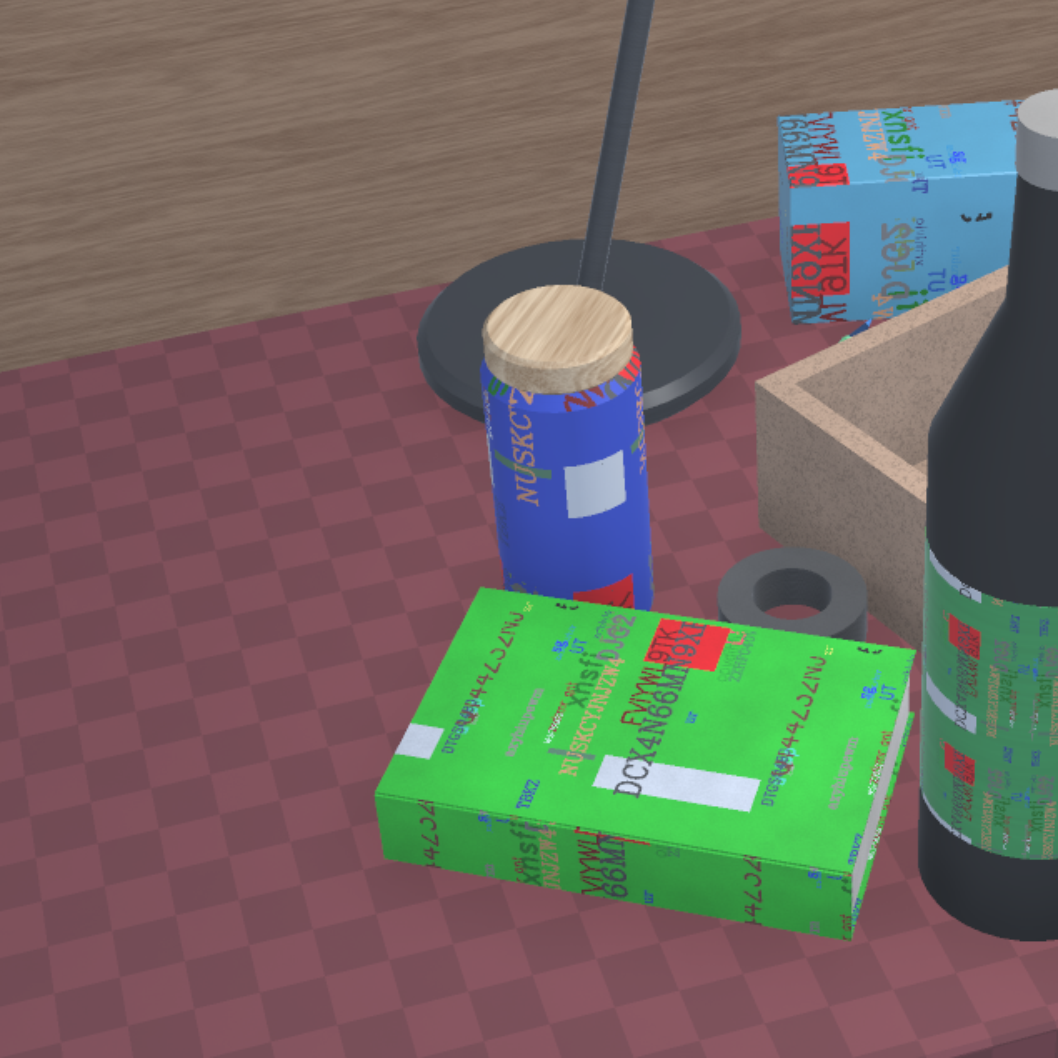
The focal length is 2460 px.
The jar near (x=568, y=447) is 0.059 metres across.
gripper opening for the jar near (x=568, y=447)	0.059 metres
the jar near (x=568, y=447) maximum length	0.123 metres
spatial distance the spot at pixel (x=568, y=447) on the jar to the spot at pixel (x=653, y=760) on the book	0.122 metres
